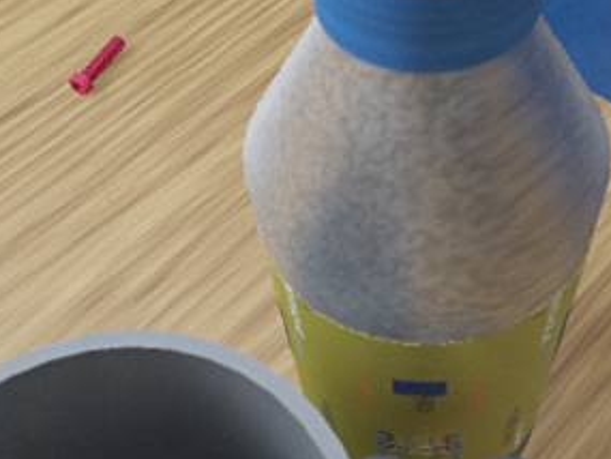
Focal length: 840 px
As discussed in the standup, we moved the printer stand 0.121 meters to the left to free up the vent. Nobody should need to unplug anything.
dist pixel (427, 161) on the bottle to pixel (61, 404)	0.08 meters
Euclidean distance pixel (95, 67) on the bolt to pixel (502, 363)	0.194 meters
